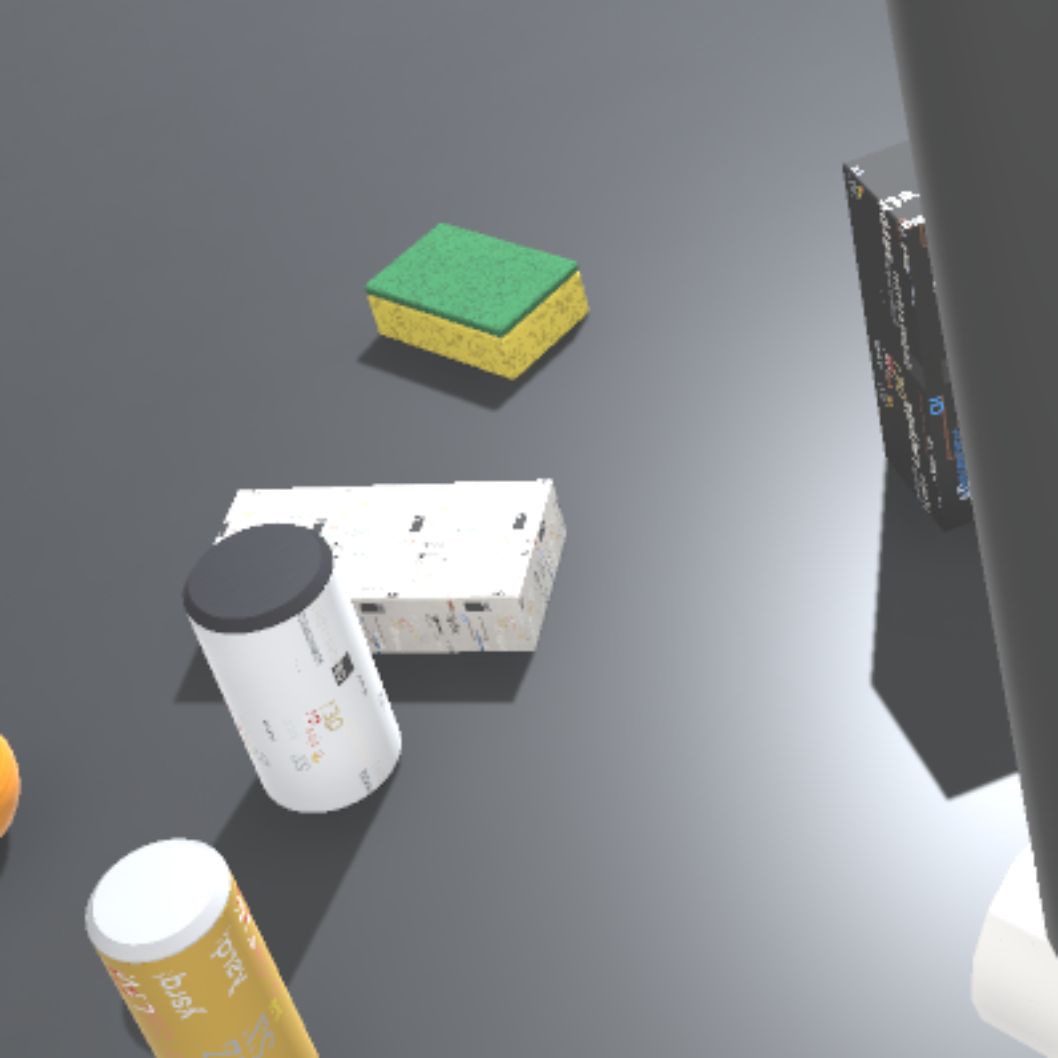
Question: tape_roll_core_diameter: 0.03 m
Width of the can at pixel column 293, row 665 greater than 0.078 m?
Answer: no

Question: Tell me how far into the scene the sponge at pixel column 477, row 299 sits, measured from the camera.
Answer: Roughly 1.137 m.

